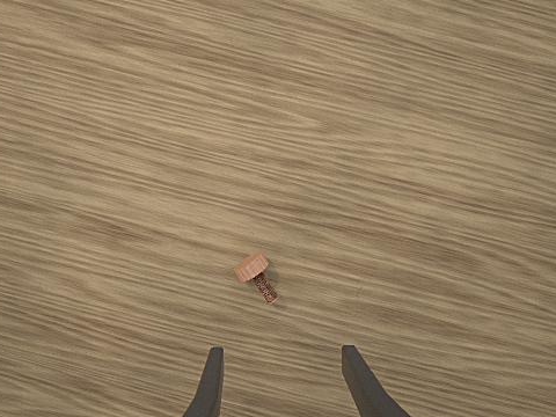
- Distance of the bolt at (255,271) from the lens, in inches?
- Somewhere near 9.4 inches.
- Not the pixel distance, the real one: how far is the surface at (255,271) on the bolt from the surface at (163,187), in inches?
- Approximately 2.8 inches.
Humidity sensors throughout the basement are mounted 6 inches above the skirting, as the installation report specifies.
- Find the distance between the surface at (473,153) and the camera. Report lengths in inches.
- The surface at (473,153) sits about 10 inches away.
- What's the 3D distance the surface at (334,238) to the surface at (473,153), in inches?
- I get 3.6 inches.
